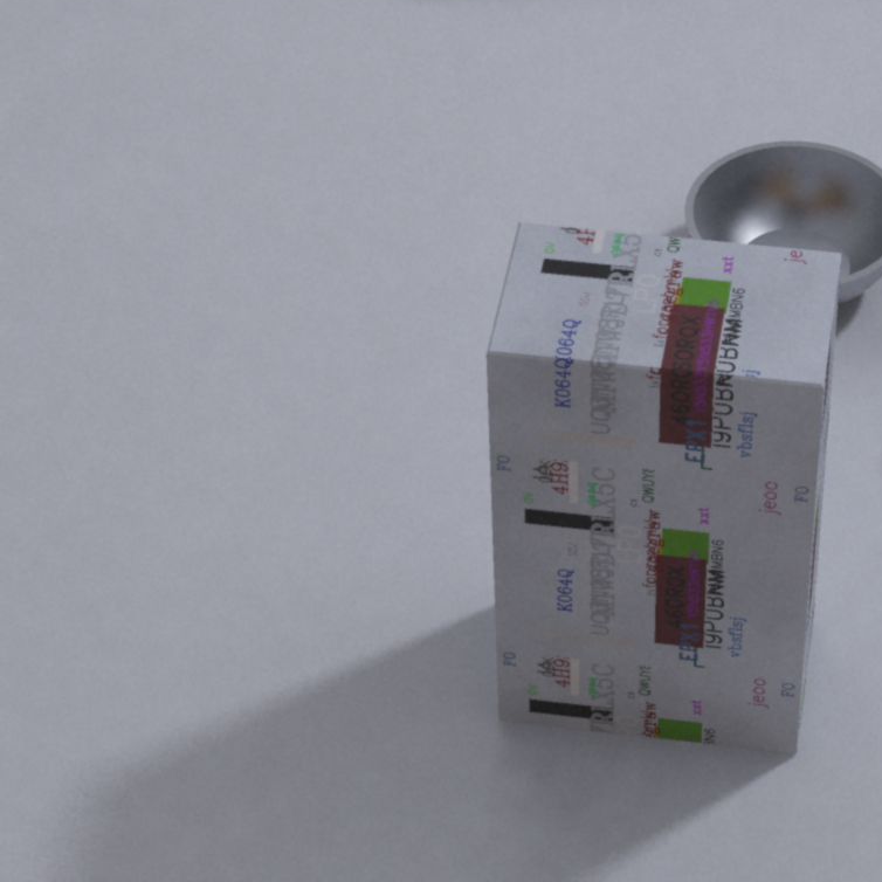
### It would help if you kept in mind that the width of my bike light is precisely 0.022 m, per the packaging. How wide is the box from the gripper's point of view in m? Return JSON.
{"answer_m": 0.097}

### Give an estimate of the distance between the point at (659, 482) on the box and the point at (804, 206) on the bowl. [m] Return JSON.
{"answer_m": 0.275}

